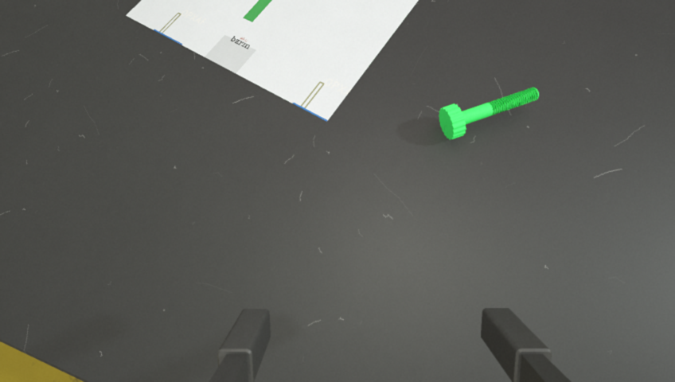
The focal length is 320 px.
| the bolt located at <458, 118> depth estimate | 18 cm |
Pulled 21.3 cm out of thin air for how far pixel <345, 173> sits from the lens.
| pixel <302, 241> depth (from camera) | 18.6 cm |
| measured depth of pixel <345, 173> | 19.7 cm |
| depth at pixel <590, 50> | 20.5 cm |
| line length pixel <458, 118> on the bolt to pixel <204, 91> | 17.5 cm |
